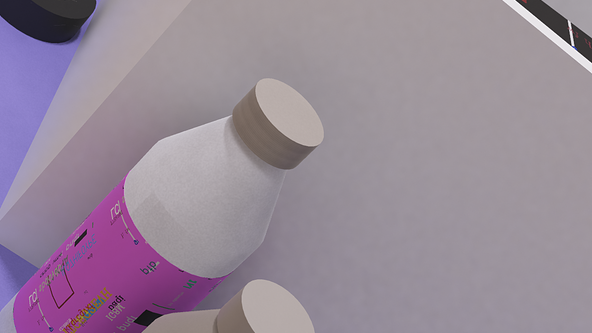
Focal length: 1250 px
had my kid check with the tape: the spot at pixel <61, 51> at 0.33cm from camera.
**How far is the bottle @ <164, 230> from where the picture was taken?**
43.2cm.

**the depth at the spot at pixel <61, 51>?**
It looks closer to 64.1cm, so I'd double-check that 0.33cm.

